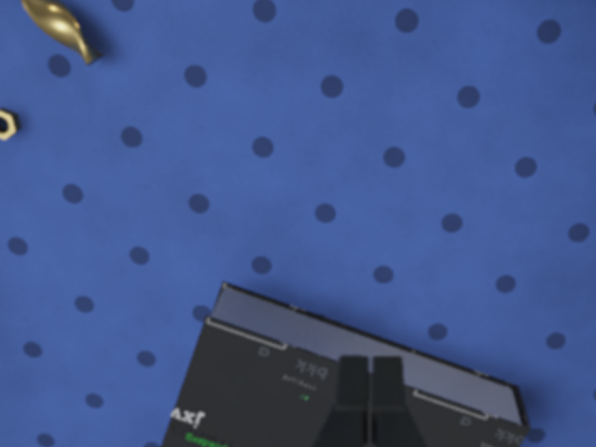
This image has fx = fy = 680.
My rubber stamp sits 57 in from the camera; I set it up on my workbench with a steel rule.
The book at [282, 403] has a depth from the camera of 10.3 in.
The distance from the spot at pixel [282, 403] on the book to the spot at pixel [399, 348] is 2.1 in.
